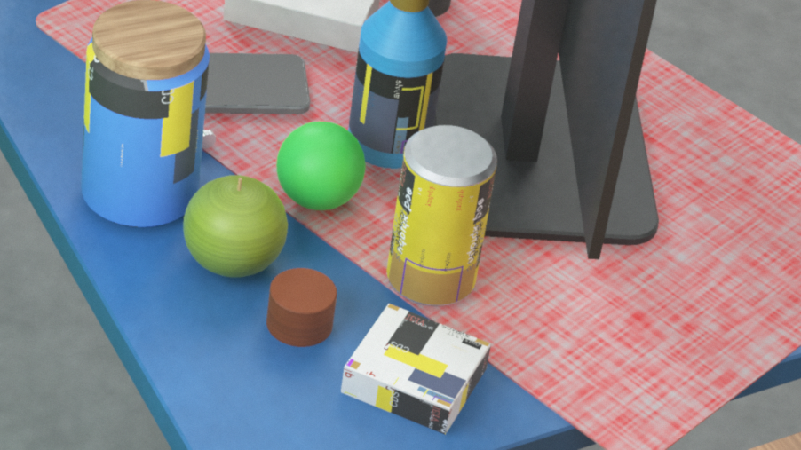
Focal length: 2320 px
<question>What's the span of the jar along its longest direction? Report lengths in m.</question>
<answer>0.17</answer>
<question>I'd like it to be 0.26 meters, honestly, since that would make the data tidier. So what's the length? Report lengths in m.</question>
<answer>0.17</answer>
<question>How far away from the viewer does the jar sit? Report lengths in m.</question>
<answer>1.64</answer>
